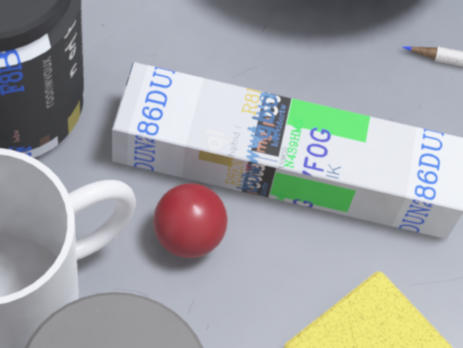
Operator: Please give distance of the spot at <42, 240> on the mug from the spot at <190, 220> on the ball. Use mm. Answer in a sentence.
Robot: In the real scene, the spot at <42, 240> on the mug and the spot at <190, 220> on the ball are separated by 82 mm, point to point.
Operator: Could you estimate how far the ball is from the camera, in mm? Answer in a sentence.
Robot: The z-distance from the camera to the ball is 593 mm.
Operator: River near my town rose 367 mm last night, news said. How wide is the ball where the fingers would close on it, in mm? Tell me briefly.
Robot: In reality, the ball is 39 mm wide.
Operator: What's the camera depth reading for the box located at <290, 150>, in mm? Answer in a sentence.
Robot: The camera is separated from the box located at <290, 150> by 620 mm.
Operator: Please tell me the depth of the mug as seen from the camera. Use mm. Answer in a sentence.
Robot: Seen from the camera, the mug lies at a depth of 609 mm.
